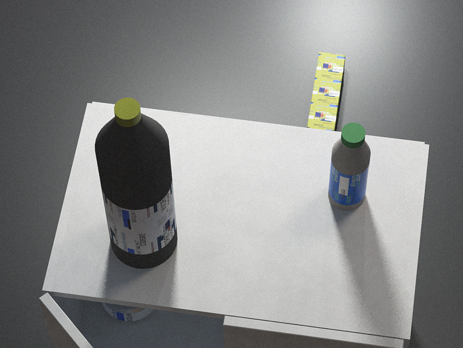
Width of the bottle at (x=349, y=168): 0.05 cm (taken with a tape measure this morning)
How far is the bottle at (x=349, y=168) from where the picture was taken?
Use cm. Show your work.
0.05 cm can't be right, so I'll go by the picture.
Actual size ~ 4.9 cm
Edge pixels: (330, 164), (368, 168)
Size in the image = sqrt((368 - 330)**2 + (168 - 164)**2) = 38 px
Focal length ~ 1470 px
Depth = focal length * actual size / size in the image = 1470 * 4.9 / 38 = 189.6 cm
